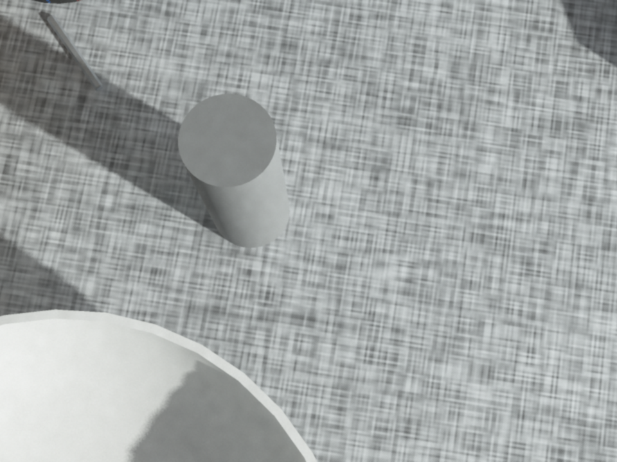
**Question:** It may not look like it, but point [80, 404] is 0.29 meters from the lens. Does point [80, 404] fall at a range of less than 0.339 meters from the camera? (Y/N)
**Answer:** Y

